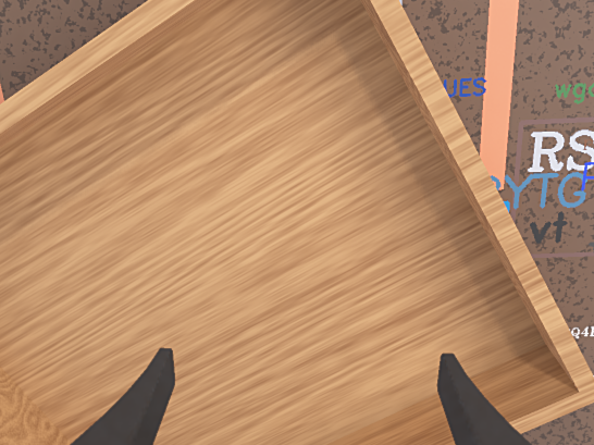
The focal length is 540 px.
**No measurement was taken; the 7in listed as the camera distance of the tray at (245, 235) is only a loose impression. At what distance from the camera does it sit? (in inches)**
Around 9in

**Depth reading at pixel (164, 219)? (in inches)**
Around 9in

